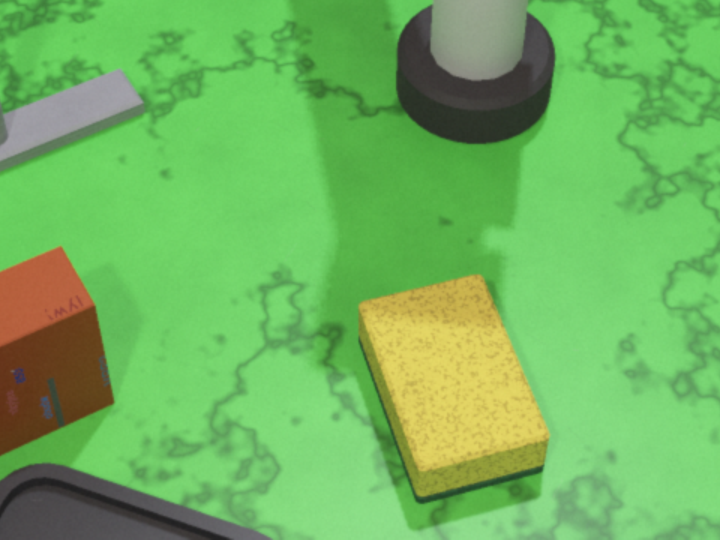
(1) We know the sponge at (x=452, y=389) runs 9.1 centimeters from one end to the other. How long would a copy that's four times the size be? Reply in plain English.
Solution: That comes to 36.4 centimeters.
